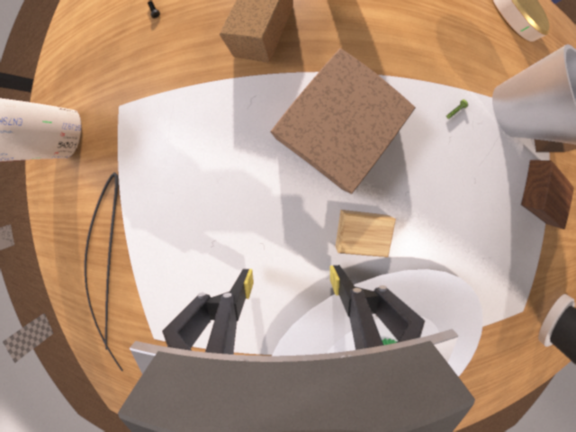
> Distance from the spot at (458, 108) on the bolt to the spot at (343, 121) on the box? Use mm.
110 mm
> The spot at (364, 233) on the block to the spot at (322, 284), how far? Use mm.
55 mm
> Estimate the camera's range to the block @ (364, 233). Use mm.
149 mm
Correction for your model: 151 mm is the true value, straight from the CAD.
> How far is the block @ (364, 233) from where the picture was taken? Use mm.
151 mm
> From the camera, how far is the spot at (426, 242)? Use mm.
167 mm
